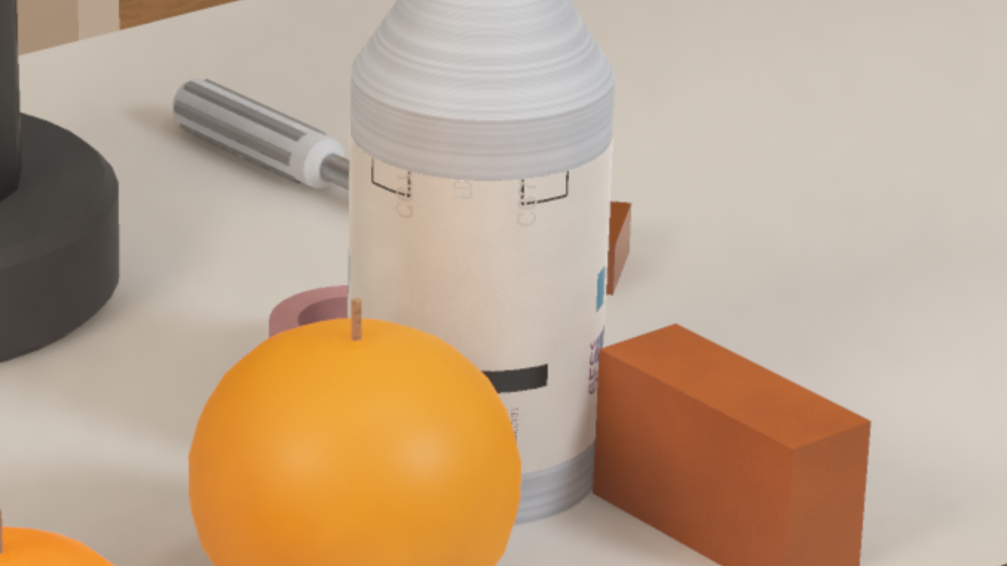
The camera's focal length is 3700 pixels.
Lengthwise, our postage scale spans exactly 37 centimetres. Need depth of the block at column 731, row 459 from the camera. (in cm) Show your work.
Actual span ≈ 7.9 cm
Edges: (597, 395), (862, 528)
Span in pixels = √((862 - 597)² + (528 - 395)²) = 297 px
Distance = focal length · actual span / span in pixels = 3700 · 7.9 / 297 = 98.4 cm
